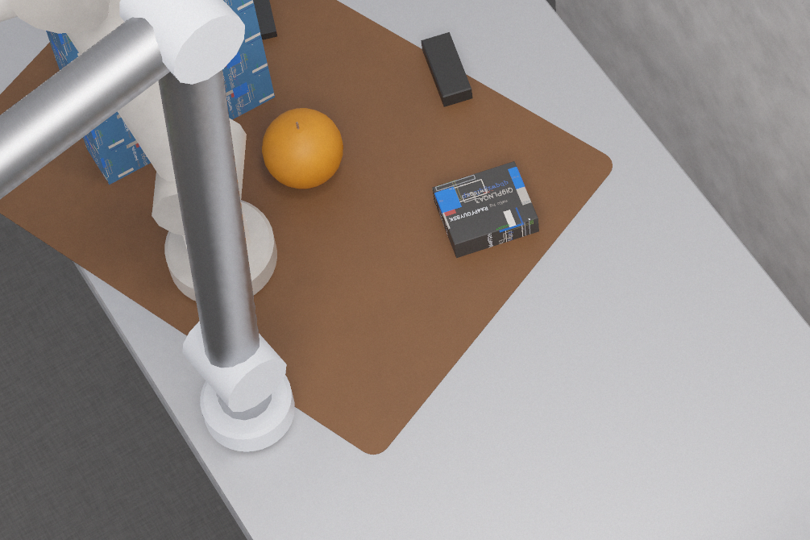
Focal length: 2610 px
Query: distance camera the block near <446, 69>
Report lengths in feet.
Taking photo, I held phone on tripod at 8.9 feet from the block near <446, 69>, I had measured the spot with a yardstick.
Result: 8.9 feet
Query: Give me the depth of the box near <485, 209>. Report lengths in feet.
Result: Roughly 8.6 feet
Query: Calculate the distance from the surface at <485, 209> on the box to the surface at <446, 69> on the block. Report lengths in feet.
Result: Roughly 0.6 feet
